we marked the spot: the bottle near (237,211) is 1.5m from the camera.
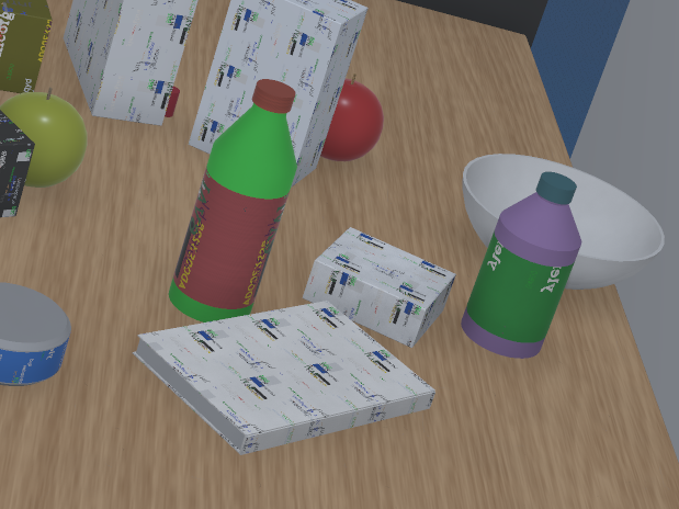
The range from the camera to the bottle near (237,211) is 1.5m.
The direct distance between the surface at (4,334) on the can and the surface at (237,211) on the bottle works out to 0.21m.
